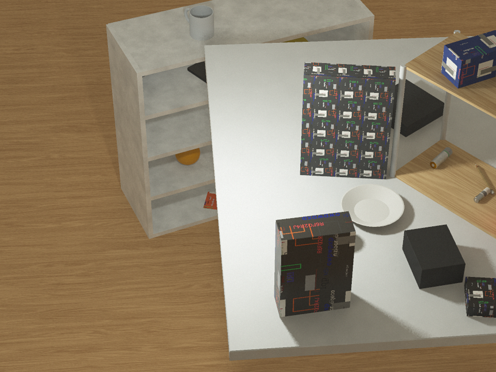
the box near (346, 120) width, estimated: 0.2 m
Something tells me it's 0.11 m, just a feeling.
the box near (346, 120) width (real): 0.2 m
